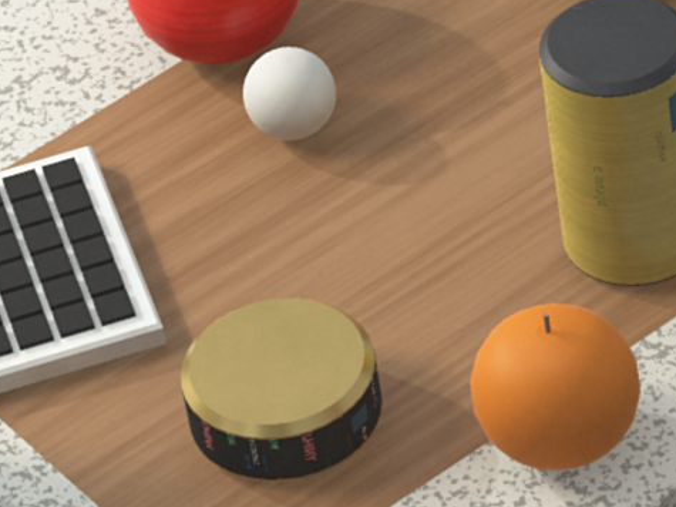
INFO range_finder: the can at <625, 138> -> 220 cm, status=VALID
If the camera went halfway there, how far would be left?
110 cm

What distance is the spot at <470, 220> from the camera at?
231 cm

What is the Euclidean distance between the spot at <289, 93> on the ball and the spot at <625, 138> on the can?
20 cm

